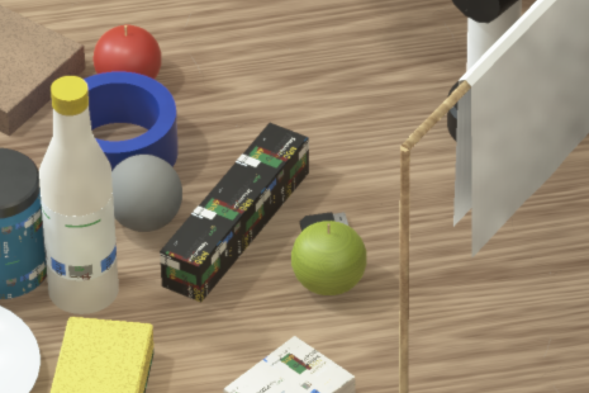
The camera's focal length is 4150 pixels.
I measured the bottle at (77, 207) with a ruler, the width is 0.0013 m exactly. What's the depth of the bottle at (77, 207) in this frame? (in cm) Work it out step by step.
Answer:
0.0013 m can't be right, so I'll go by the picture.
True size ~ 5.9 cm
Edges: (41, 197), (111, 192)
Size in the image = sqrt((111 - 41)**2 + (197 - 192)**2) = 70 px
Depth = focal length * true size / size in the image = 4150 * 5.9 / 70 = 349.8 cm
